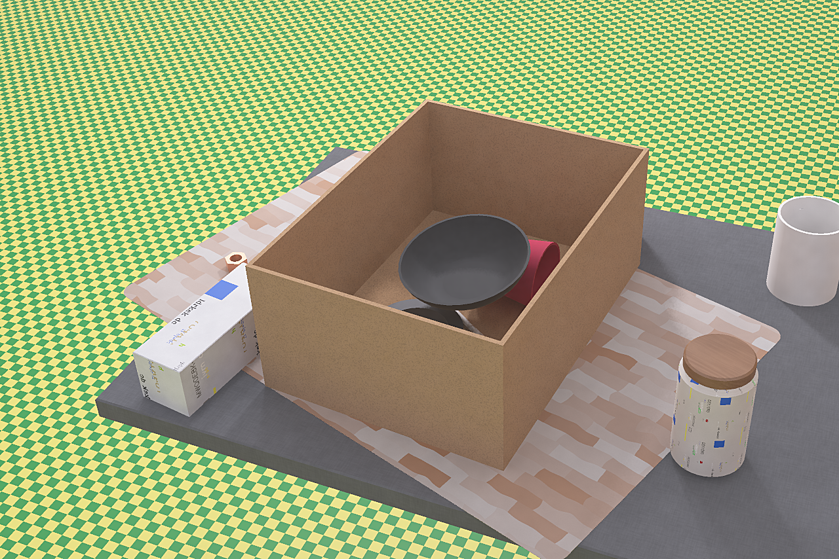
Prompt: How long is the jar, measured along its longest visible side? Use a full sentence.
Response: The longest visible dimension of the jar is 5.8 inches.

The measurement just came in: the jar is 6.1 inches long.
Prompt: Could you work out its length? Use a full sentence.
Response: The true length of the jar, not its pixel size, is 6.1 inches.

